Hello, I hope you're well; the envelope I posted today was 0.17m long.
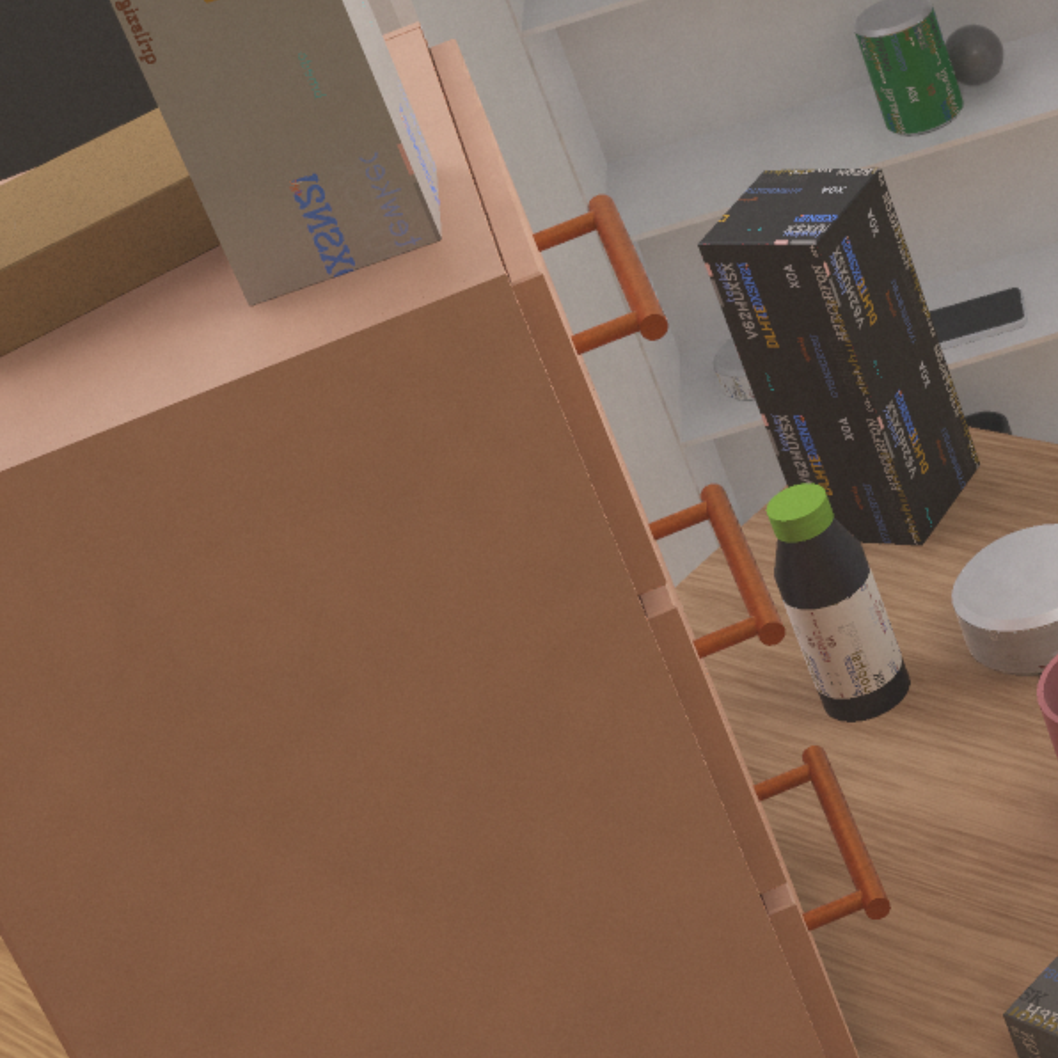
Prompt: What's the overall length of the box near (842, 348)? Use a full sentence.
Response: The longest visible dimension of the box near (842, 348) is 0.21m.

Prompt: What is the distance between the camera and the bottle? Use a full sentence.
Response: The z-distance from the camera to the bottle is 1.49m.

